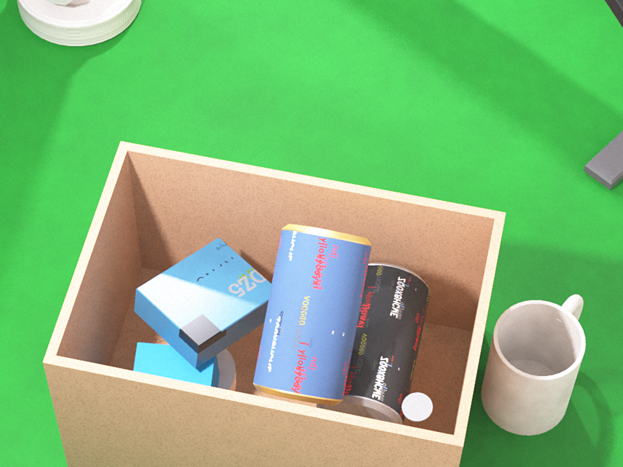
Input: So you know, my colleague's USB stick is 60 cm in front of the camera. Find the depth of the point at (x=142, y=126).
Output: 149.2 cm
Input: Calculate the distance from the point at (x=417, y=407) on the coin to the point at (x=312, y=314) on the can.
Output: 12 cm
